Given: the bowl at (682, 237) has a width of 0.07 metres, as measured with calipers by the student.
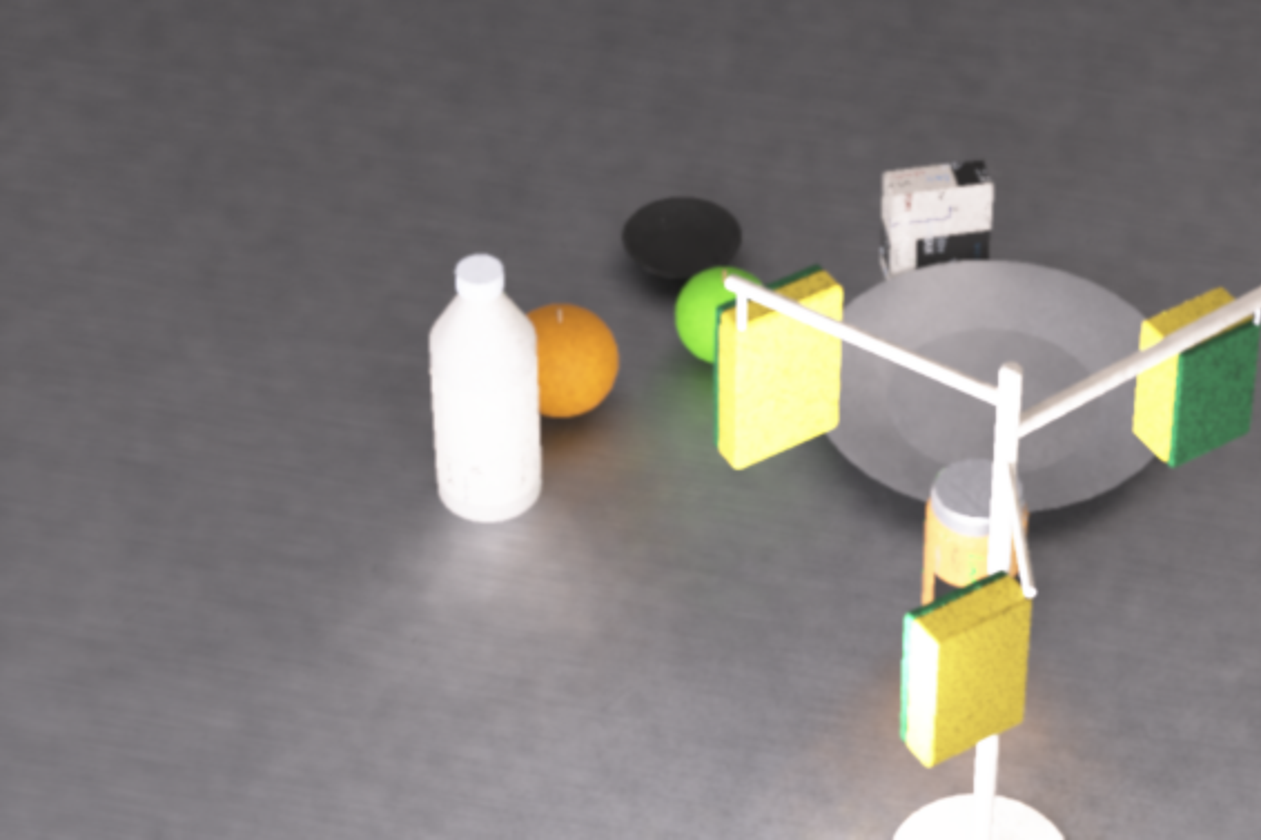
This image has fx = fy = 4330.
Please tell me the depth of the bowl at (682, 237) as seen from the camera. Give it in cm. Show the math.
Actual span = 7.0 cm (from the question)
Endpoints: (622, 237), (740, 237)
Apparent span = 740 - 622 = 118 px
Distance = focal length * actual span / apparent span = 4330 * 7.0 / 118 = 256.9 cm
